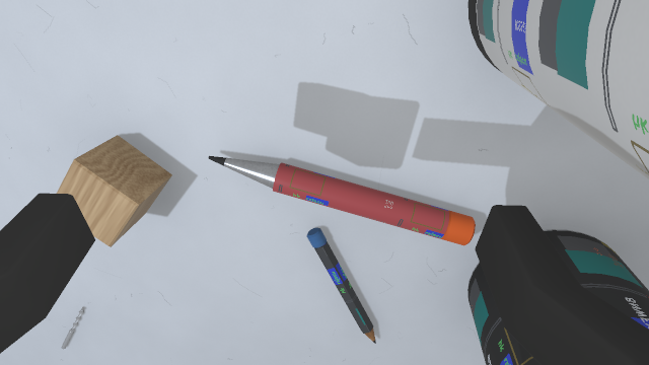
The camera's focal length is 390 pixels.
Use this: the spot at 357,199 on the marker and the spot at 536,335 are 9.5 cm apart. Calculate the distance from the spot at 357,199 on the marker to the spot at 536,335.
9.5 cm.
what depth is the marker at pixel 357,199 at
16.3 cm.
